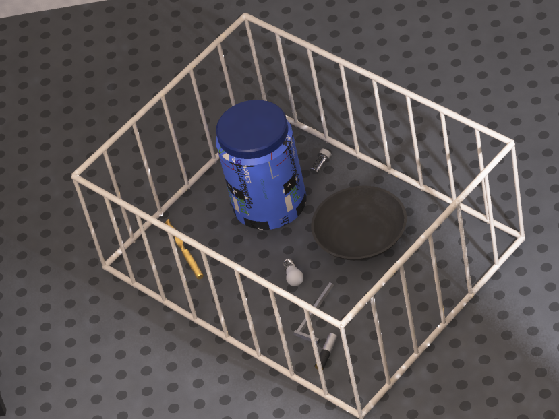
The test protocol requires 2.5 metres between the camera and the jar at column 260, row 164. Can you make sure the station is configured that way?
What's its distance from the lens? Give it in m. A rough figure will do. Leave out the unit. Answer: 2.3
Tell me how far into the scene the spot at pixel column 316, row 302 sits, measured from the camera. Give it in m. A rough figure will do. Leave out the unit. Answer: 2.3
